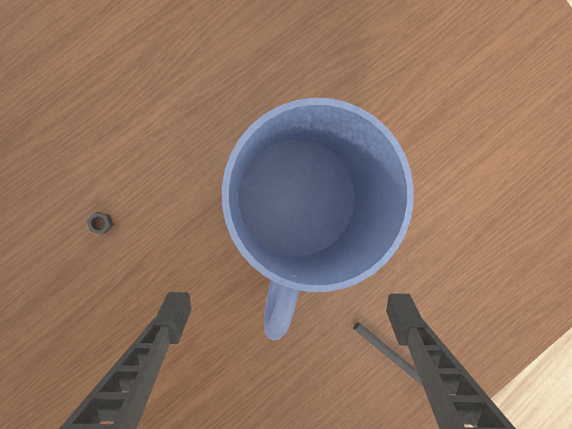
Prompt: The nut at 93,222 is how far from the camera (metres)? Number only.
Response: 0.234

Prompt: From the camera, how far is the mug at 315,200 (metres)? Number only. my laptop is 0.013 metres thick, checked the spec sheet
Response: 0.245

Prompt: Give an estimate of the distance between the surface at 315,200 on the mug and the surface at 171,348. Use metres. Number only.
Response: 0.141

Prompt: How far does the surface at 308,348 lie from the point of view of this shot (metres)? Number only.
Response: 0.252

